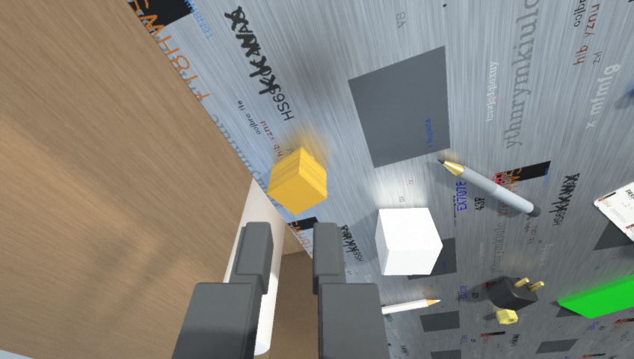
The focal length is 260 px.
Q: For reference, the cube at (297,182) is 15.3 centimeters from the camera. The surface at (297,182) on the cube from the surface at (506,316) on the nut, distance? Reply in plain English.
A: I get 33.9 centimeters.
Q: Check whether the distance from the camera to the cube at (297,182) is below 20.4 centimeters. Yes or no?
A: Yes
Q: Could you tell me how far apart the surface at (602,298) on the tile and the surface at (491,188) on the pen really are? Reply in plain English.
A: 26.4 centimeters
